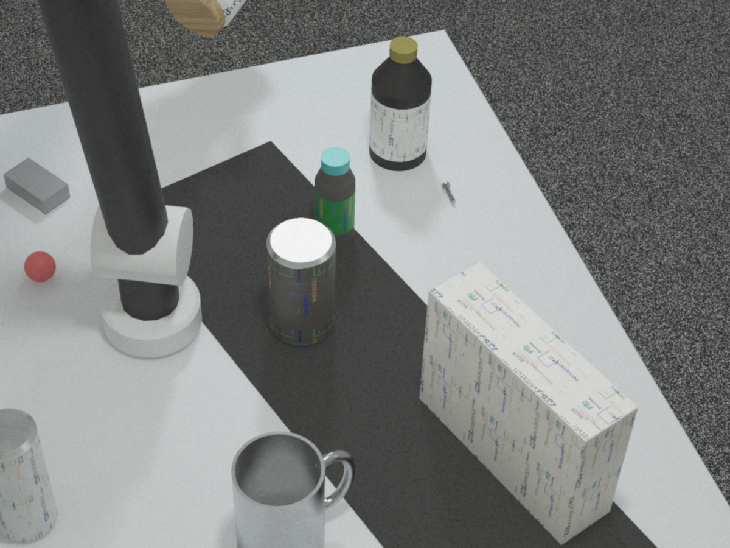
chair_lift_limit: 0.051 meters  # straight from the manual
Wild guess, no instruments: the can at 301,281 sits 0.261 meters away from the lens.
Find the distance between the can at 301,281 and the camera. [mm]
1339 mm.

